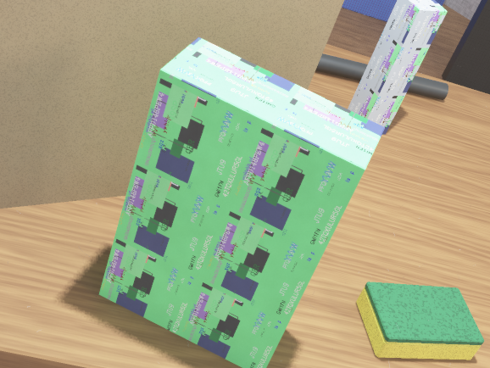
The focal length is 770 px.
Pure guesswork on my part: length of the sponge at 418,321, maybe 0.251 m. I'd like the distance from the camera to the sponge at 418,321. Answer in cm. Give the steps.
True size ≈ 10.6 cm
Endpoints: (363, 319), (475, 322)
Size in the image = √((475 − 363)² + (322 − 319)²) = 112 px
Depth = focal length × true size ÷ size in the image = 770 × 10.6 ÷ 112 = 72.9 cm
